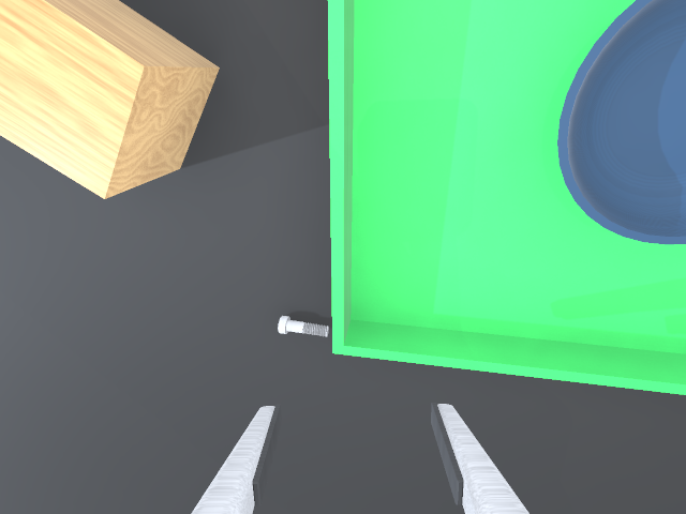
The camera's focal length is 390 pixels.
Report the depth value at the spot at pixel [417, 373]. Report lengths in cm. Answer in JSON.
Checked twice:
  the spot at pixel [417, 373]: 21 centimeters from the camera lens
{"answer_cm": 21}
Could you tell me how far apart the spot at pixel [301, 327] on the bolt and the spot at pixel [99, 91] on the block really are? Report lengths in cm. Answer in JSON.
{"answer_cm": 13.2}
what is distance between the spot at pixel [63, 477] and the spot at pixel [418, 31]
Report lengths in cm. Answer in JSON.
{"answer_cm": 41.4}
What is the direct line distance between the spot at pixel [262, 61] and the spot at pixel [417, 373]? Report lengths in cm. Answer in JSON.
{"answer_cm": 16.9}
